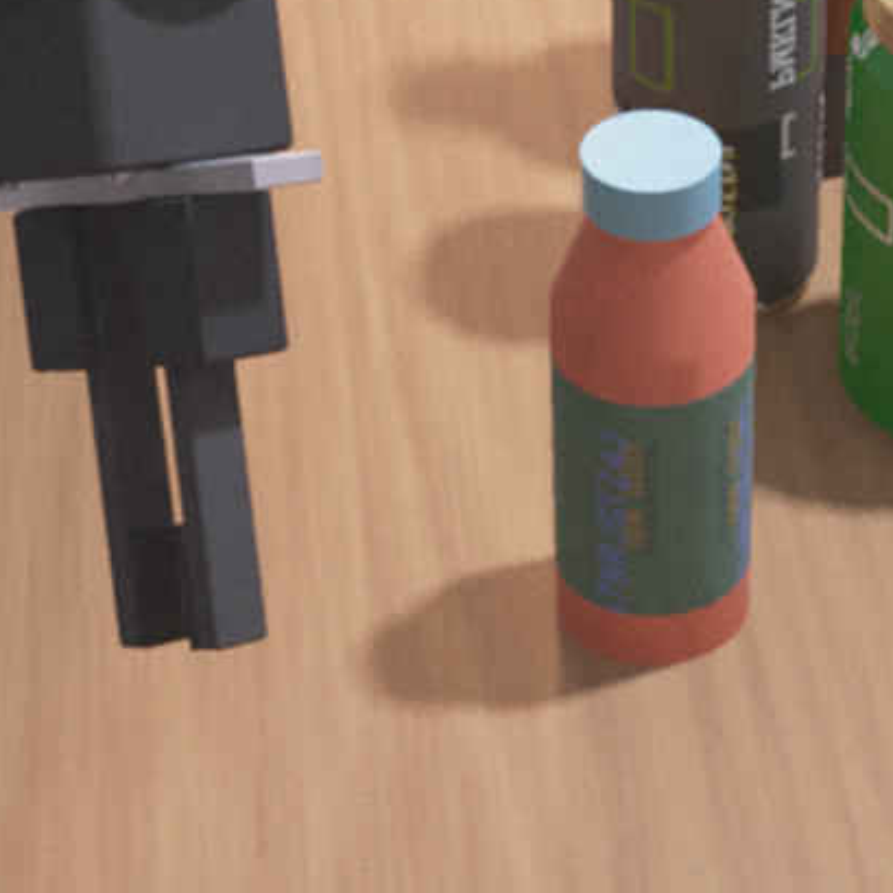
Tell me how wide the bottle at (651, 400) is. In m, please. 0.044 m
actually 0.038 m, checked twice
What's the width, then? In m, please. 0.038 m
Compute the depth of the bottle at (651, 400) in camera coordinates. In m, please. 0.742 m
